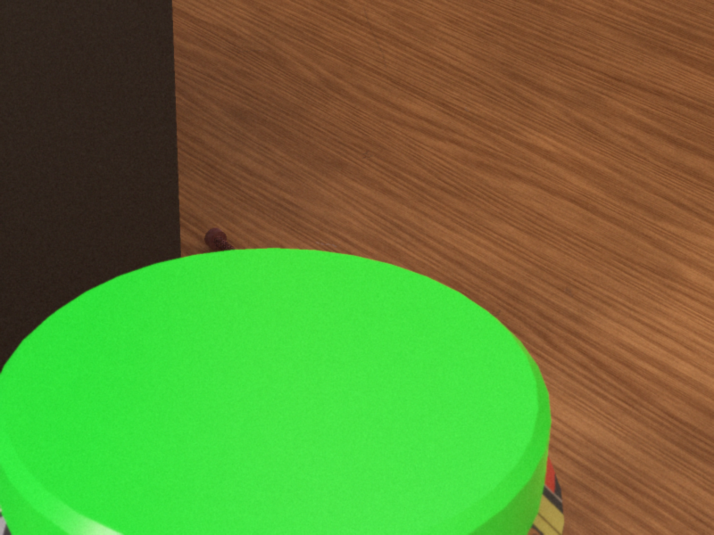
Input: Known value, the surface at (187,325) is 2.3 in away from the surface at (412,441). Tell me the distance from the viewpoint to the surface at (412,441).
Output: 11.7 in
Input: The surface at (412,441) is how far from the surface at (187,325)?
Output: 2.3 in
